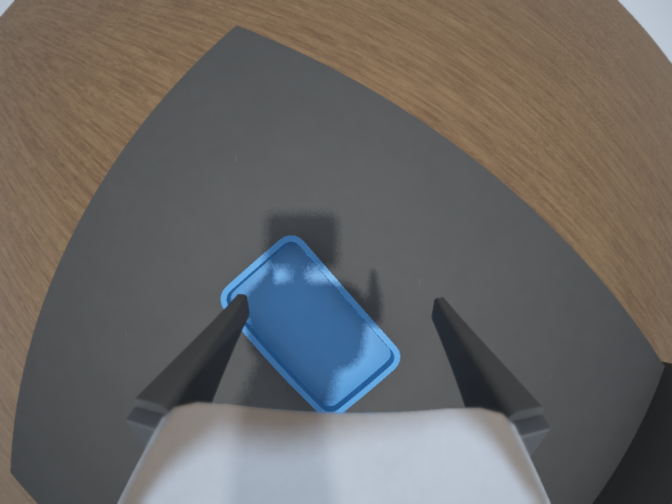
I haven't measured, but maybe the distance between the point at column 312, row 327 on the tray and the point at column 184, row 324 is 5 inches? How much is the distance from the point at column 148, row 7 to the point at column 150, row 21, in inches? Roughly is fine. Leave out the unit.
7
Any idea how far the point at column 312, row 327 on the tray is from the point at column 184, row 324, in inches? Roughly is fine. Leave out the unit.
7
